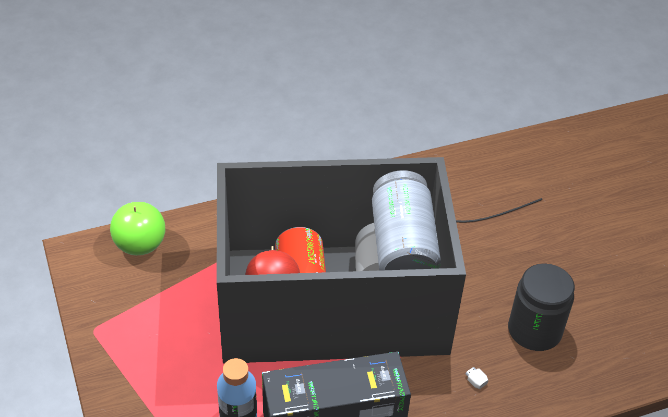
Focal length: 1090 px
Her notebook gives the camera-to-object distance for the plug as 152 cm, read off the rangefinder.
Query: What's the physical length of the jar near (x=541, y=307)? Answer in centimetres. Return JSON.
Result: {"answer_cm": 13}
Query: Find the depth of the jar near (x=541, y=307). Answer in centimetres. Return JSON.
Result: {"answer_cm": 150}
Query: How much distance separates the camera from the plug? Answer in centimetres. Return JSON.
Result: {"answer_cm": 152}
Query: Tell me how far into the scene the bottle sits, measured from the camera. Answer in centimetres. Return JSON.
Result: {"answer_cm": 140}
